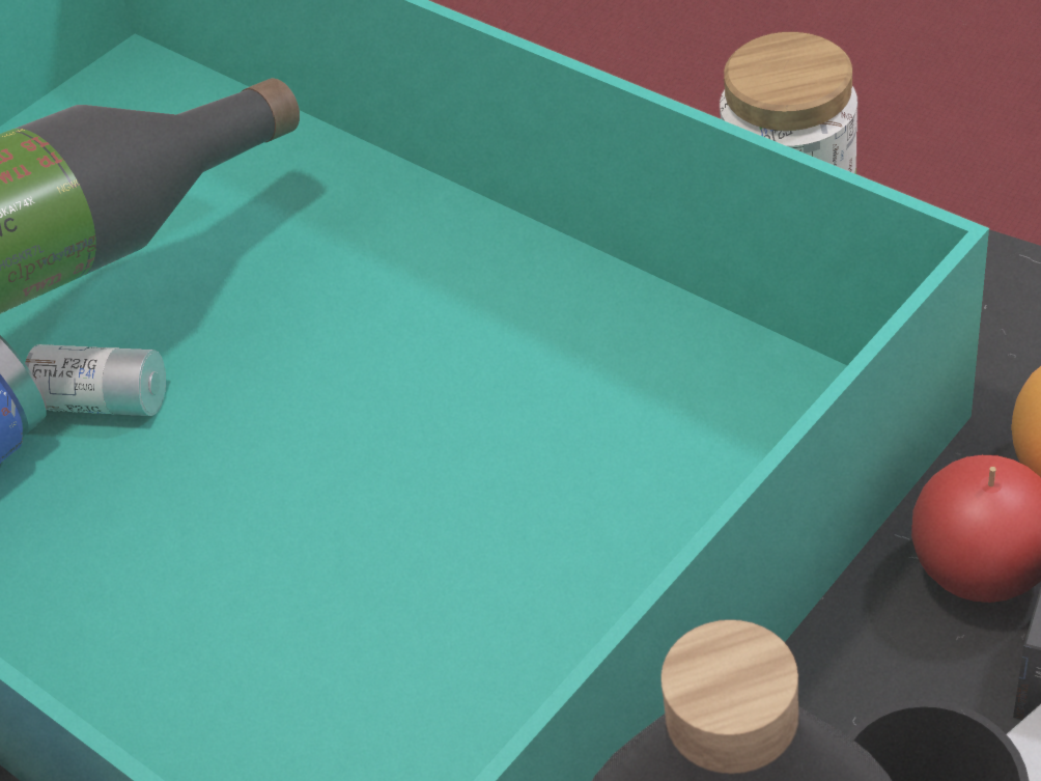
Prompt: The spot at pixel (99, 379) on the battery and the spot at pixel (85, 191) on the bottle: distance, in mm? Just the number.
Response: 97

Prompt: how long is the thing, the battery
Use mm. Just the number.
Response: 63

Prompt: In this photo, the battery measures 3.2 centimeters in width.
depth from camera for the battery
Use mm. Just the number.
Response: 880

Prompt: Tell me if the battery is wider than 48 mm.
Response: no

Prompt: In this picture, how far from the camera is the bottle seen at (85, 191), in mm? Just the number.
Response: 836

